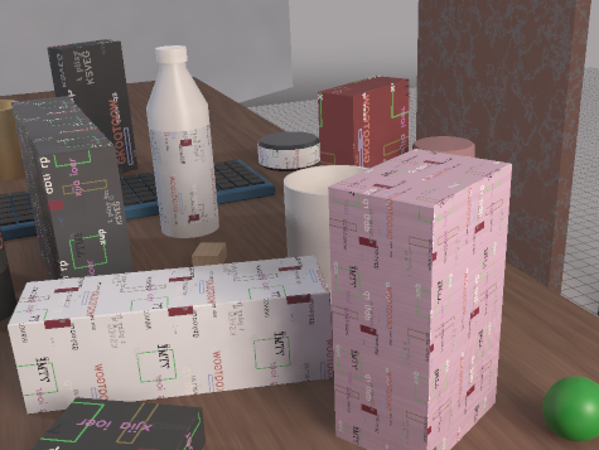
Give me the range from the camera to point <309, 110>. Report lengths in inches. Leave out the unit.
204.7
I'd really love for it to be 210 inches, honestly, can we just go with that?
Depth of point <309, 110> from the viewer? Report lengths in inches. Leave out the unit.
204.7
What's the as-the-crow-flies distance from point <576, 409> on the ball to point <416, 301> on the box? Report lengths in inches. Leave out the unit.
5
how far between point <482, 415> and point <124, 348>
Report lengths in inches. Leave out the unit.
9.5
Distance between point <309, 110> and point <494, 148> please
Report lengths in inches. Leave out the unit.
124.3
